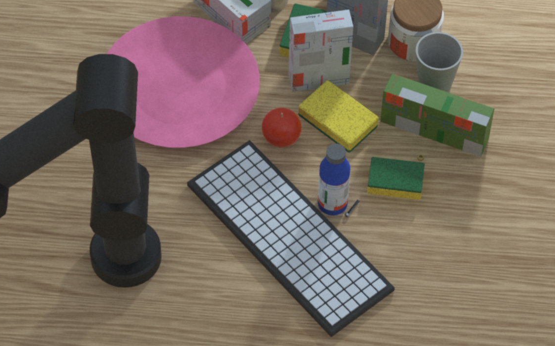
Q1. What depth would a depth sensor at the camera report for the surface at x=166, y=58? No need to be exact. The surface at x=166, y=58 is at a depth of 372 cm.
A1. 372 cm

